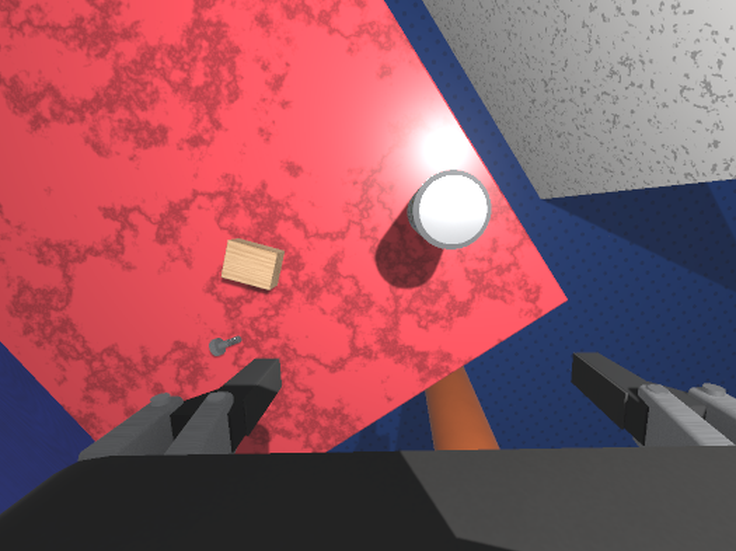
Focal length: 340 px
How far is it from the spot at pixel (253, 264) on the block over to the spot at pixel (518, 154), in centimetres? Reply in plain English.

From the spot at pixel (253, 264) on the block to the spot at pixel (518, 154) it is 79.9 cm.

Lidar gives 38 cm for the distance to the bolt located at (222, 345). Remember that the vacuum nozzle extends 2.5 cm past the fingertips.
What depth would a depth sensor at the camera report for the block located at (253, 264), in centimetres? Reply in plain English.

The camera depth at the block located at (253, 264) is 34.8 cm.

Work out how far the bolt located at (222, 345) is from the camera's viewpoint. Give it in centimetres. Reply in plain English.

Relative to the camera, the bolt located at (222, 345) sits at a depth of 38 cm.

